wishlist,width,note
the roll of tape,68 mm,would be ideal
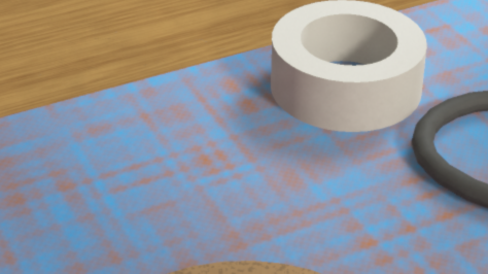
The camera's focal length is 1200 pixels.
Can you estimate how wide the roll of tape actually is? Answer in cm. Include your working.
Depth ≈ 38.6 cm
Edge pixels: (272, 63), (423, 68)
Span in pixels = √((423 − 272)² + (68 − 63)²) = 151 px
True span = depth × span in pixels / focal length = 38.6 × 151 / 1200 = 4.9 cm
